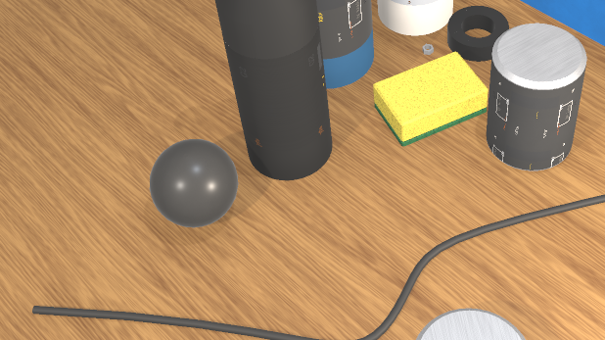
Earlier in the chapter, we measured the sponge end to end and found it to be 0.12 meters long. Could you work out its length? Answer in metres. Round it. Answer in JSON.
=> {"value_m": 0.12}
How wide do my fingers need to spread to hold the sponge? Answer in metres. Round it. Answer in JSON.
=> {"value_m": 0.08}
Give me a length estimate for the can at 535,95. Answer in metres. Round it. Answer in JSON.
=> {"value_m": 0.16}
